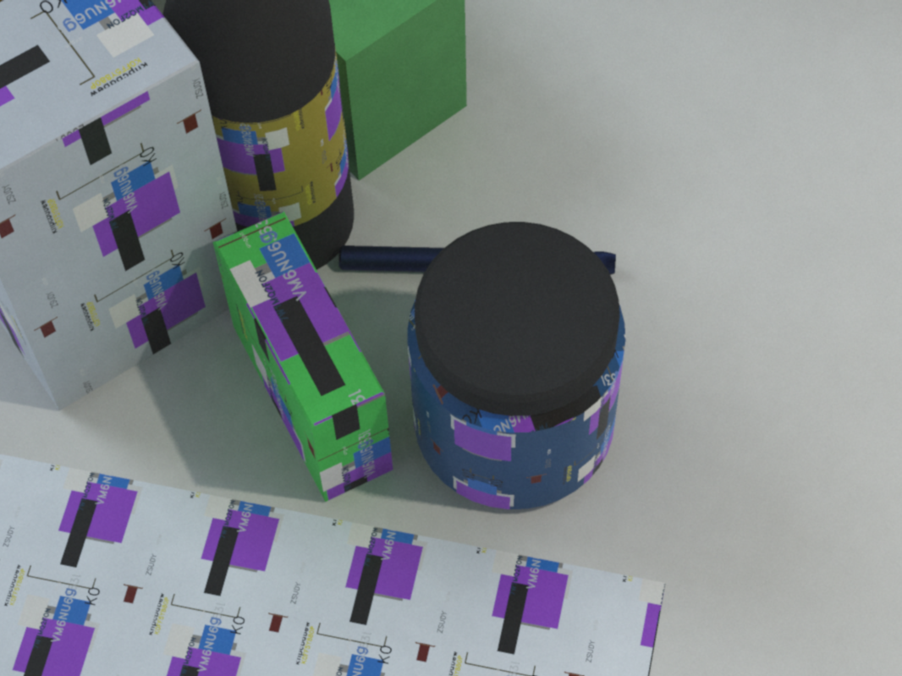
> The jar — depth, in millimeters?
690 mm
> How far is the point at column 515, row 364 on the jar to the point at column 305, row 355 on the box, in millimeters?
82 mm
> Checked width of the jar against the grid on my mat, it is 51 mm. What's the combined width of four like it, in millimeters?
204 mm
